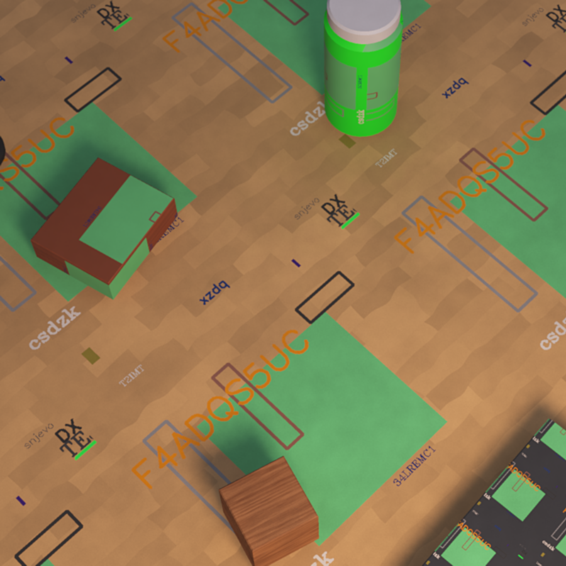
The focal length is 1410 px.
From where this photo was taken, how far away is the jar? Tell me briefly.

1123 millimetres, roughly.

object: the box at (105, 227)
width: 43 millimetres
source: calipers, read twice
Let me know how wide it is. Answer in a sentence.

The stated value is 43 millimetres.

